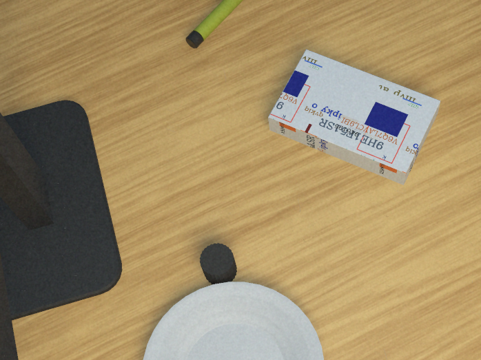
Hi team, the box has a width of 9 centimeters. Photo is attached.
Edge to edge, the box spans 9 centimeters.
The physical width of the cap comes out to 3 centimeters.
